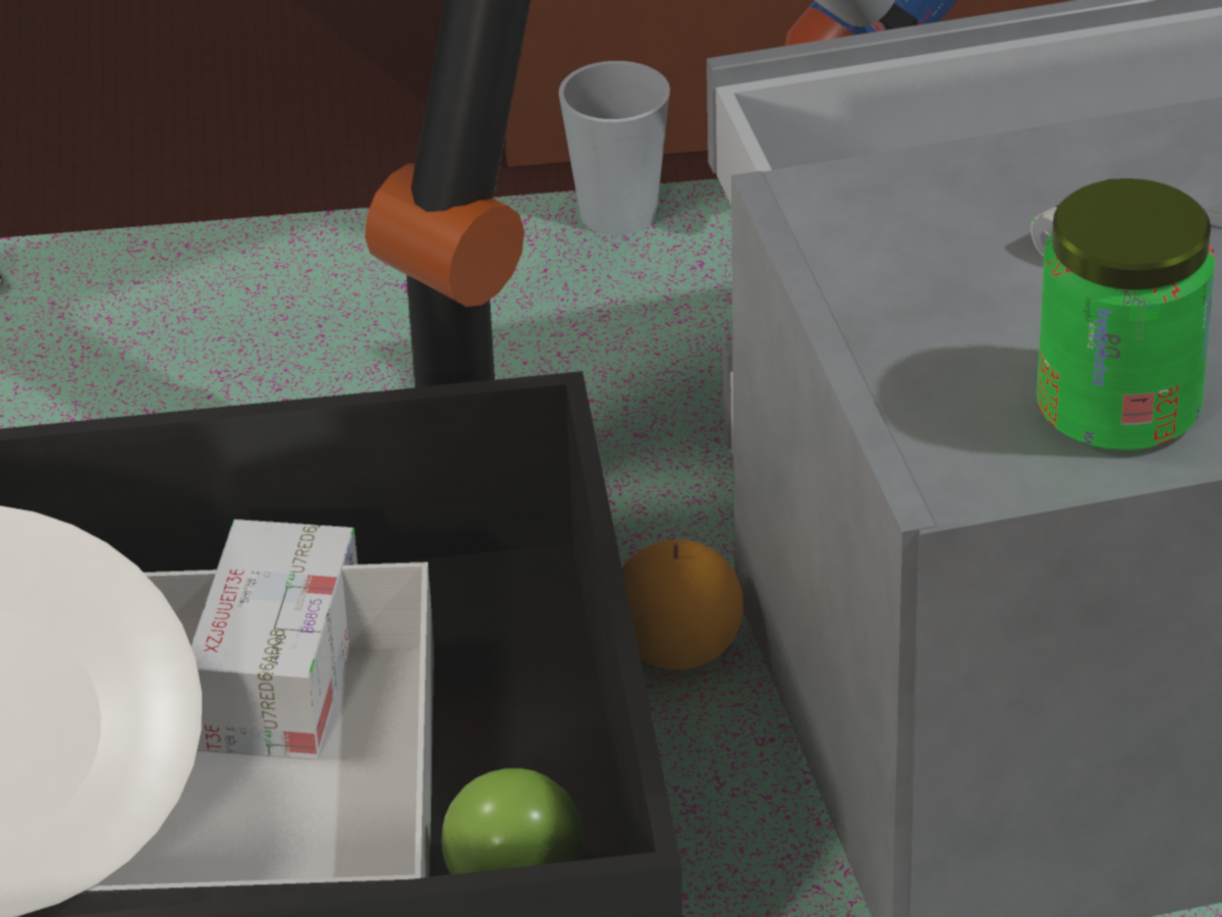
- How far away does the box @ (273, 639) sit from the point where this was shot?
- 2.07 m
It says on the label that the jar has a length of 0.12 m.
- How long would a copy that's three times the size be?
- 0.36 m
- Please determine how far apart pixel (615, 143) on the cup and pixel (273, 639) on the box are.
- 0.46 m
